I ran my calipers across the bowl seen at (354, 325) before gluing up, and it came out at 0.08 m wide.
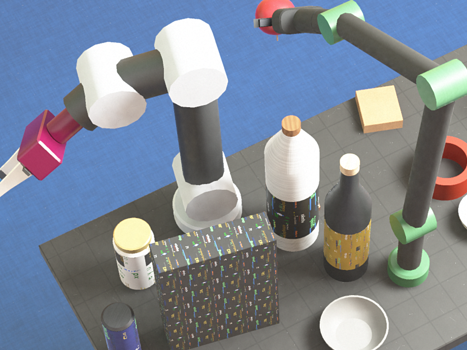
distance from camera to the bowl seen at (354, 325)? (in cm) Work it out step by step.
Physical span ≈ 8.0 cm (from the question)
Opposite edges: (331, 303), (377, 348)
Span in pixels = sqrt((377 - 331)^2 + (348 - 303)^2) = 64 px
Focal length ≈ 1490 px
Distance = focal length * physical span / span in pixels = 1490 * 8.0 / 64 = 186.2 cm
